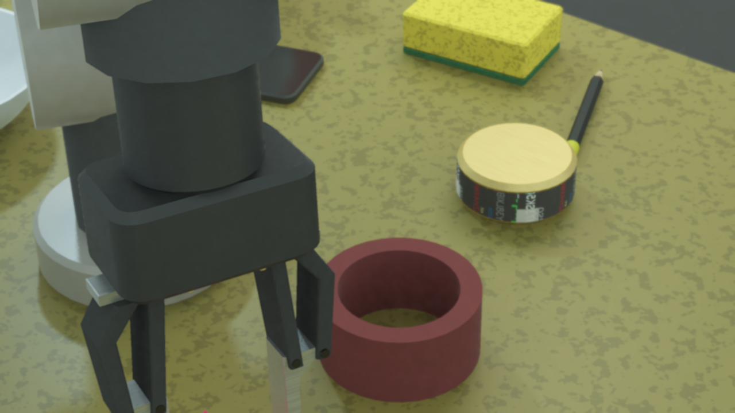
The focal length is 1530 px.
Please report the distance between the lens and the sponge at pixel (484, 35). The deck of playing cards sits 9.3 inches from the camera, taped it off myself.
The camera is 48 inches from the sponge at pixel (484, 35).

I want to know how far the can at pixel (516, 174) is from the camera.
Around 42 inches.

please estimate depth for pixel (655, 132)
About 46.1 inches.

